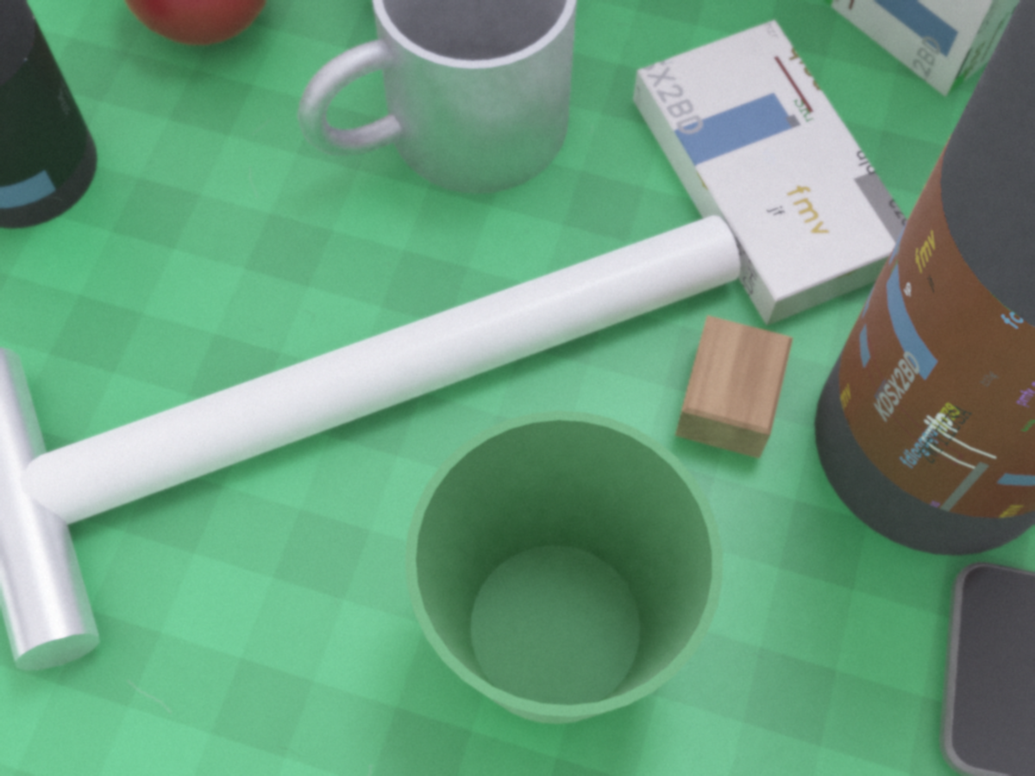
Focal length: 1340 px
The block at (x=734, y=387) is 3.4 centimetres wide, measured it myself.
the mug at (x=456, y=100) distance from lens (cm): 52.2
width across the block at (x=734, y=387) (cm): 3.4
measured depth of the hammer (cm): 50.9
